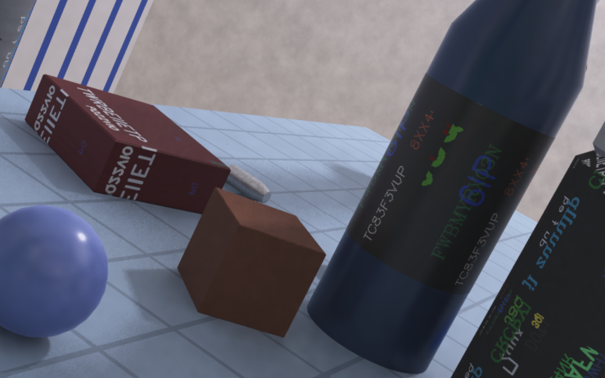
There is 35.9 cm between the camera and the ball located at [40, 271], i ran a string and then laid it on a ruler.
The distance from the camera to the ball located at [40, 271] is 35.9 cm.
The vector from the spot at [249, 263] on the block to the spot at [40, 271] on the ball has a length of 14.4 cm.
